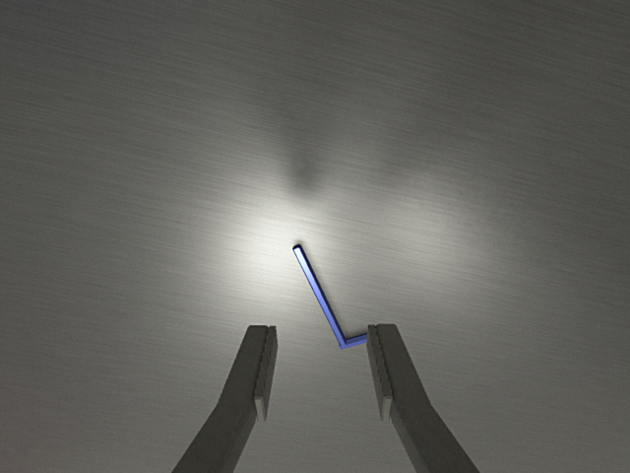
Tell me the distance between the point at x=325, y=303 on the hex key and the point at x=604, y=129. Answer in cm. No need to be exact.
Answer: It's about 16 cm.
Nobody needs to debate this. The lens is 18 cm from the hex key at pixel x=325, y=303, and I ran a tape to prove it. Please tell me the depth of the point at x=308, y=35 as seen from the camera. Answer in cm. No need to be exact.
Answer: It's 12 cm away.
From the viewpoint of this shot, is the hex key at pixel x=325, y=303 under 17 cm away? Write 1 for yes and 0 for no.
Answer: 0
